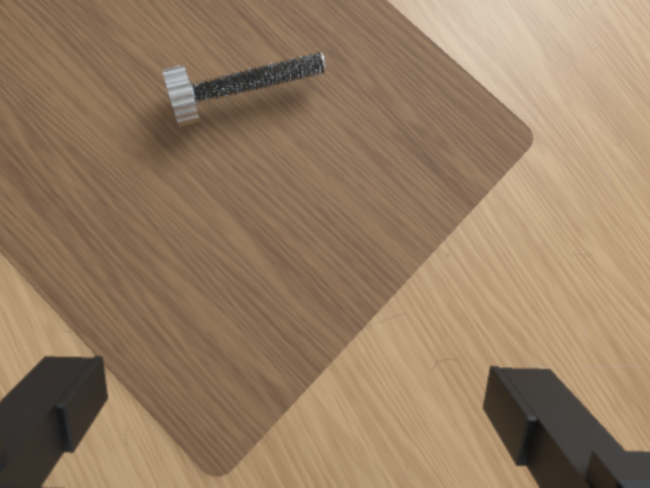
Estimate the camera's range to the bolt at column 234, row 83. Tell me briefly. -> It's about 0.189 m away.
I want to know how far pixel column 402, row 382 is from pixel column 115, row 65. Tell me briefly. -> My estimate is 0.191 m.
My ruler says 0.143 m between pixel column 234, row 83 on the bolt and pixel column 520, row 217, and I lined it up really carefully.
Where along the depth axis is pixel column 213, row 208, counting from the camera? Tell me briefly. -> The camera is 0.19 m from pixel column 213, row 208.
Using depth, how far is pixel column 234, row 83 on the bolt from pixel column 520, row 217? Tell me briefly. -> It comes to 0.143 m.
